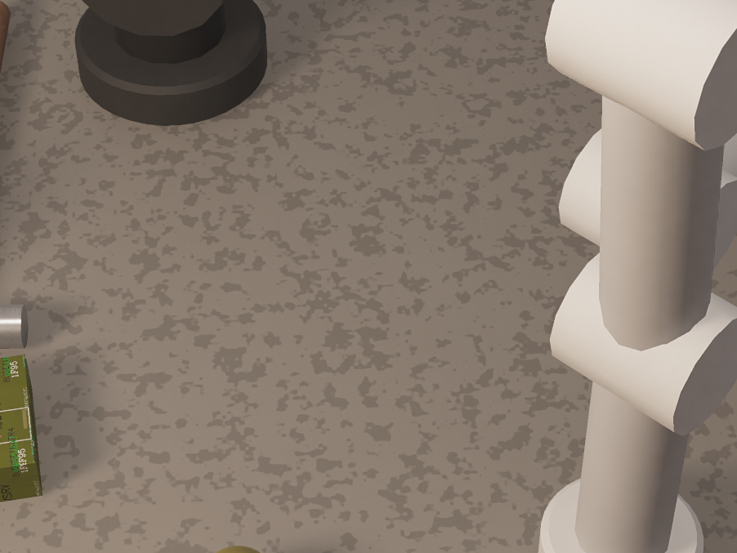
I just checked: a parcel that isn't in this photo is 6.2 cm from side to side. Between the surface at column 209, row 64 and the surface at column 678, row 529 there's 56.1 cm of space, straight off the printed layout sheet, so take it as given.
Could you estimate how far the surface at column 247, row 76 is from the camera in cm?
155.8
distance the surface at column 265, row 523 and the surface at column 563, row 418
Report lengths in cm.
22.2
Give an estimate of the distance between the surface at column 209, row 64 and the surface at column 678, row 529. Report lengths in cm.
56.1
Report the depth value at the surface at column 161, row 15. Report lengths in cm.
148.7
